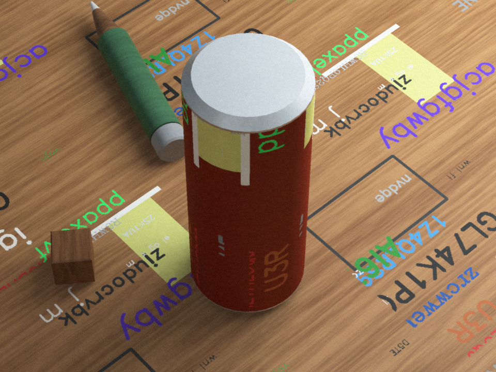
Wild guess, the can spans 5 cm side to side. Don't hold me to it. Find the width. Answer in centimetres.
5.2

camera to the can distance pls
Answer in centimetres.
52.7

